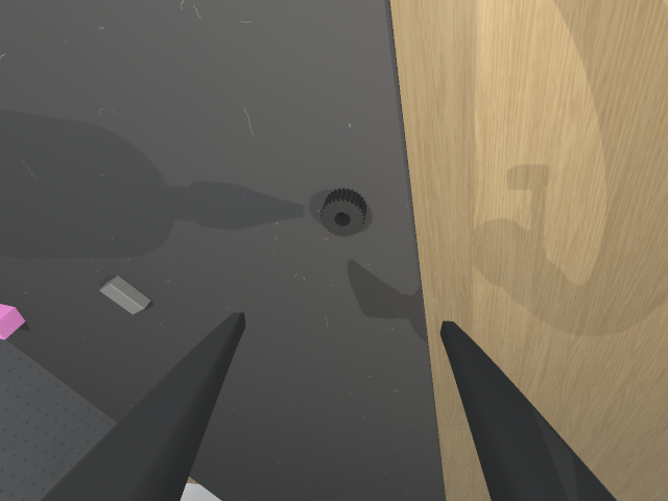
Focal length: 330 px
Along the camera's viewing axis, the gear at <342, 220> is 24.5 centimeters out.
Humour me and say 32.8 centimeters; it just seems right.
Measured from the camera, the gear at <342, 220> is 24.5 centimeters away.
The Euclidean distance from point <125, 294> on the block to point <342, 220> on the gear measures 25.4 centimeters.
